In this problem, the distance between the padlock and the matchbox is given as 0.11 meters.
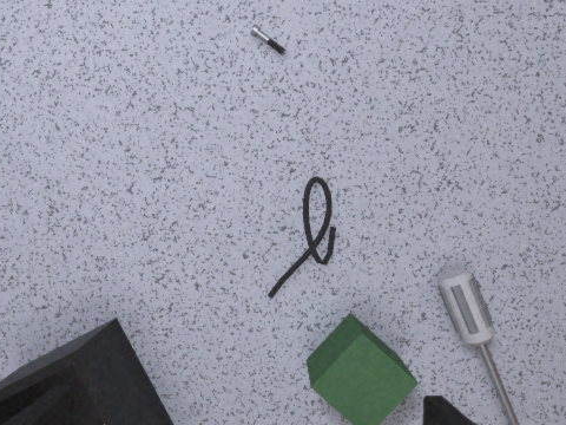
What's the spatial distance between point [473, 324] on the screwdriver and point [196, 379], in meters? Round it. 0.2 meters
